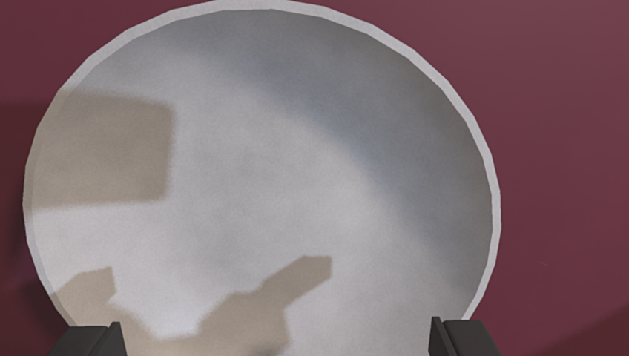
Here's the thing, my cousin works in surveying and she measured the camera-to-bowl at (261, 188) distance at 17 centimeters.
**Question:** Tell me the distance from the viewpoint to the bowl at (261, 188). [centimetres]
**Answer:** 17

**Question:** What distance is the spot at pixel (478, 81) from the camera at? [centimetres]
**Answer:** 15.9

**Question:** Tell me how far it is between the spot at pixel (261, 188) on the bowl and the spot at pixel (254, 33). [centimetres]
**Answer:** 6.7

